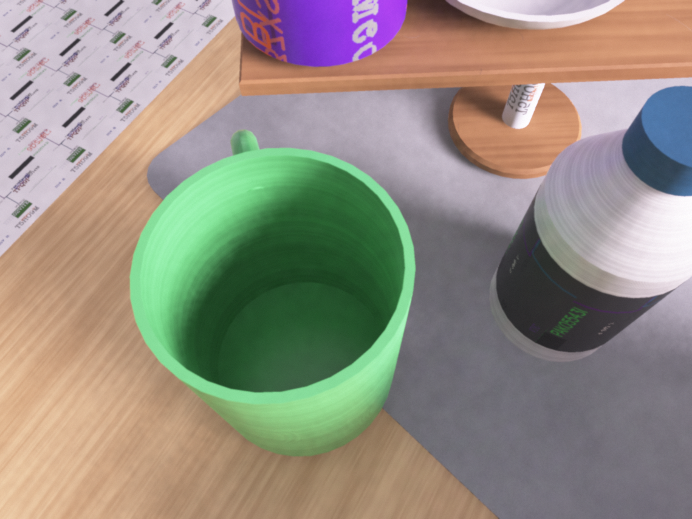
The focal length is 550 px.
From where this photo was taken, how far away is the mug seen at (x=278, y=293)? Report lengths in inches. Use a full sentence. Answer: Measured from the camera, the mug seen at (x=278, y=293) is 10.5 in away.
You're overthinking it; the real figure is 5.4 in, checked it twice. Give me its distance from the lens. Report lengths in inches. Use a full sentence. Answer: In camera coordinates, the mug seen at (x=278, y=293) has a depth of 5.4 in.
